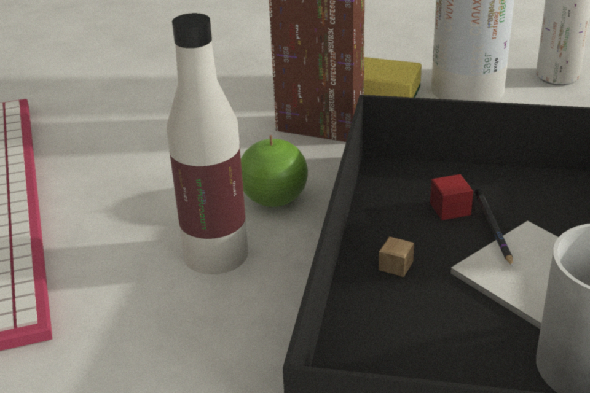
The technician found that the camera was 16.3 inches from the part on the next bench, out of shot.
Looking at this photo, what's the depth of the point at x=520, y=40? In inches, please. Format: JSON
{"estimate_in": 47}
